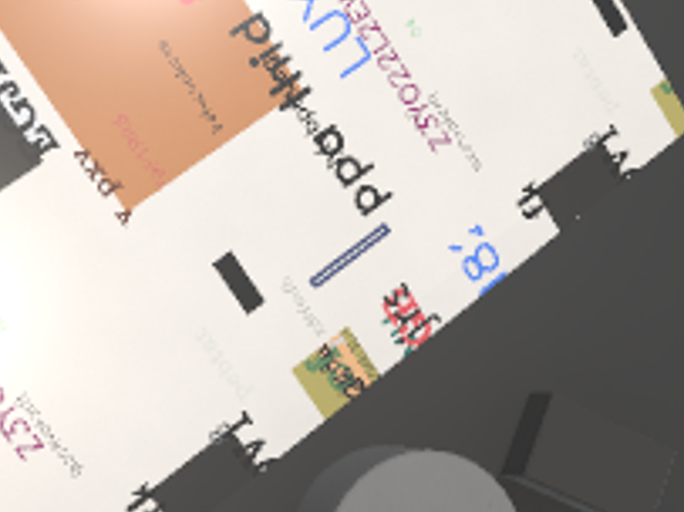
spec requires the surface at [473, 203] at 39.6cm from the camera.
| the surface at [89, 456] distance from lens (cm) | 25 |
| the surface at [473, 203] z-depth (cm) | 29.9 |
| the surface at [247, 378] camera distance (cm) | 26.8 |
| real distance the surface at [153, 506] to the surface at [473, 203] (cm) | 11.6 |
